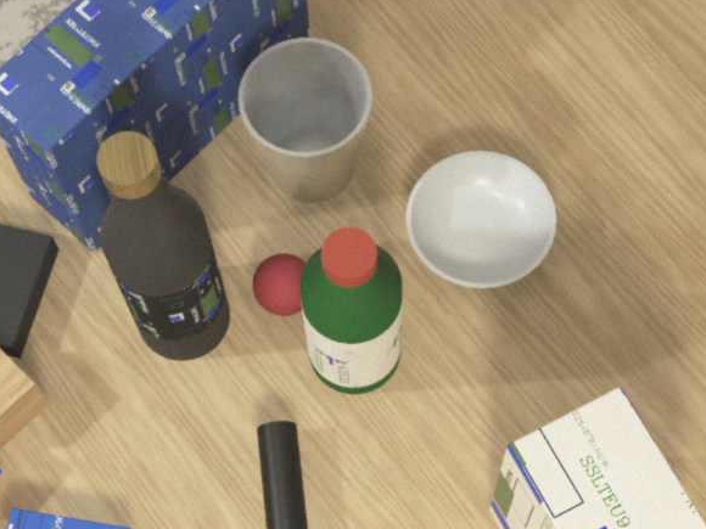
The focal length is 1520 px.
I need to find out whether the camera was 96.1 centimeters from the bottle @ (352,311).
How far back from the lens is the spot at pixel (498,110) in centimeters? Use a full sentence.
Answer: The spot at pixel (498,110) sits 102.9 centimeters from the camera.
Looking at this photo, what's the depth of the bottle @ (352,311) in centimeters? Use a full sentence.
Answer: The scene depth at the bottle @ (352,311) is 84 centimeters.
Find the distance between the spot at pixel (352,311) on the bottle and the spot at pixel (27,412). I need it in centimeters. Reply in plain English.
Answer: Straight-line distance, the spot at pixel (352,311) on the bottle to the spot at pixel (27,412): 23.4 centimeters.
